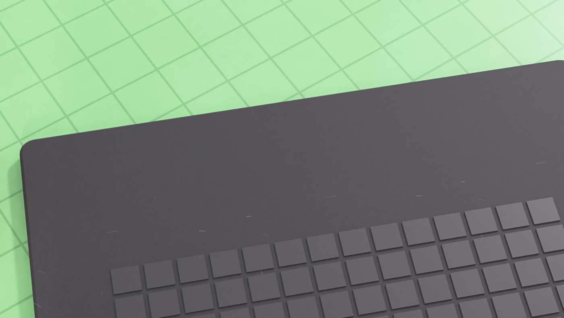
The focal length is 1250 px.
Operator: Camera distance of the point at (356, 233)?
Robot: about 727 mm
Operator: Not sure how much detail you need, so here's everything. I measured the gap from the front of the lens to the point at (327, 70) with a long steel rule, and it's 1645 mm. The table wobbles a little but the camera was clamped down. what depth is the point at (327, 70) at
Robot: 1645 mm
